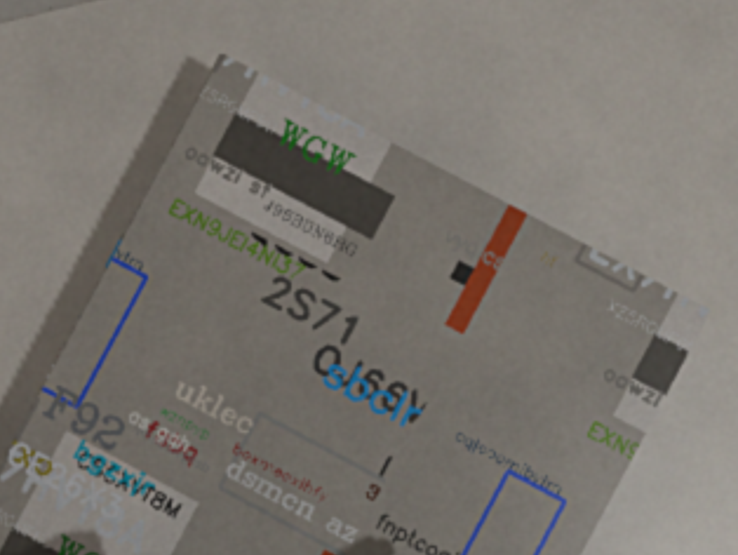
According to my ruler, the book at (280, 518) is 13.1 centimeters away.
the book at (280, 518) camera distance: 13.1 centimeters
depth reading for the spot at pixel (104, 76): 15.7 centimeters
